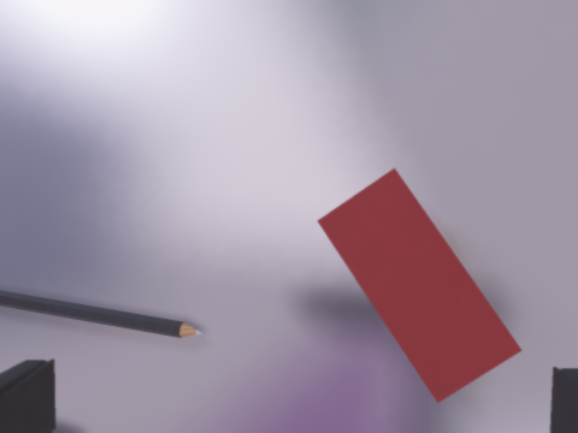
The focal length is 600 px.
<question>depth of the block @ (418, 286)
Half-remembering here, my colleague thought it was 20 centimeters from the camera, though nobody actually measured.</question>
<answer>Roughly 20.1 centimeters.</answer>
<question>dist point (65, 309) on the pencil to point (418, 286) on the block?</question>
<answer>Roughly 16.3 centimeters.</answer>
